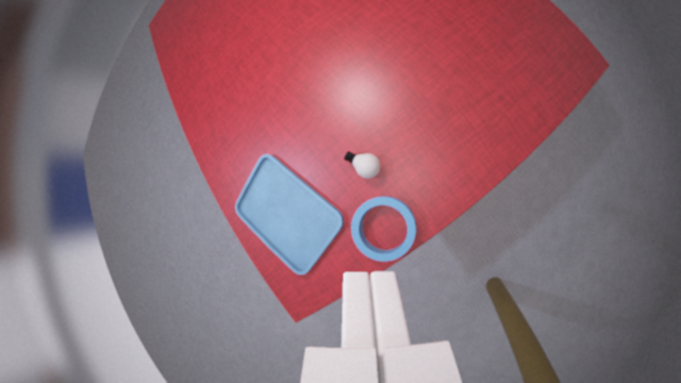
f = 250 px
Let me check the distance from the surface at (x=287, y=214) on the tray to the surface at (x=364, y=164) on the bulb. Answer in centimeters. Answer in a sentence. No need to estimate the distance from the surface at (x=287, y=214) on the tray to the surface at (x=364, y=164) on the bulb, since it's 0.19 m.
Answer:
You said it's 19 cm.
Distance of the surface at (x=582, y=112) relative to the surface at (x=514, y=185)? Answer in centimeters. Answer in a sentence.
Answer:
I get 63.4 cm.
